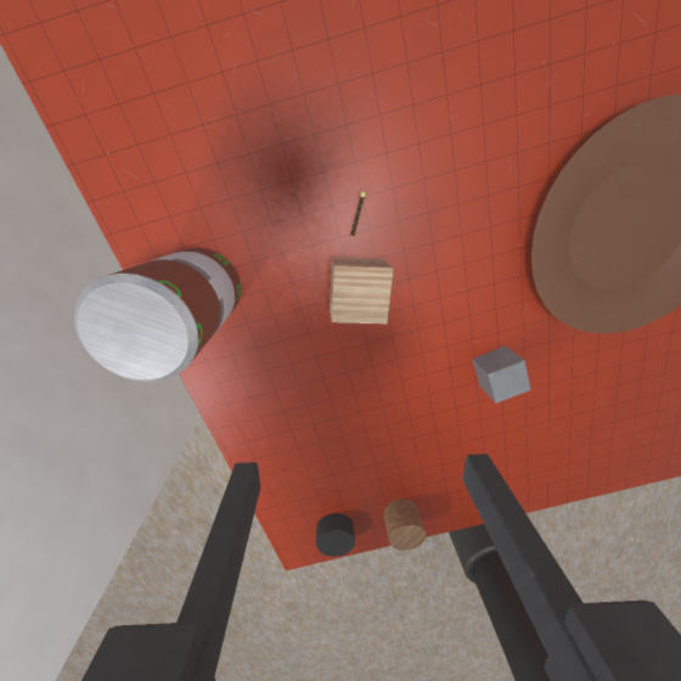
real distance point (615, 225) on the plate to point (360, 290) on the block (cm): 25
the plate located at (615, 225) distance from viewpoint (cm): 29
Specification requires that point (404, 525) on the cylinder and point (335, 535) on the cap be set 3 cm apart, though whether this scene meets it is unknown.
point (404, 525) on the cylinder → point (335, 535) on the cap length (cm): 9
